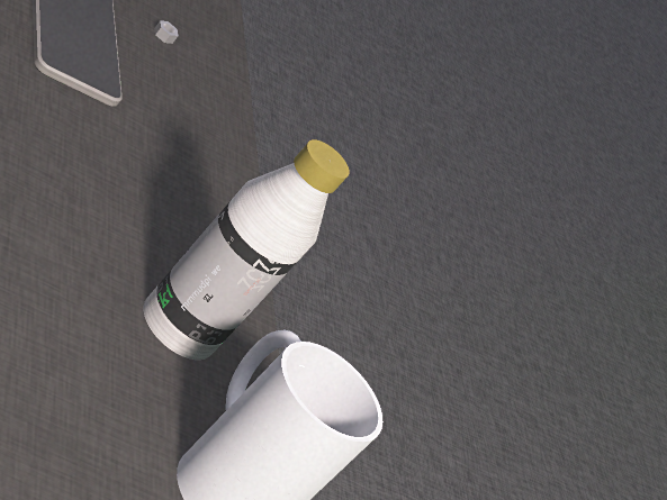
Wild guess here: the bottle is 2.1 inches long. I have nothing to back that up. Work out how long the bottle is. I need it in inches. 6.3
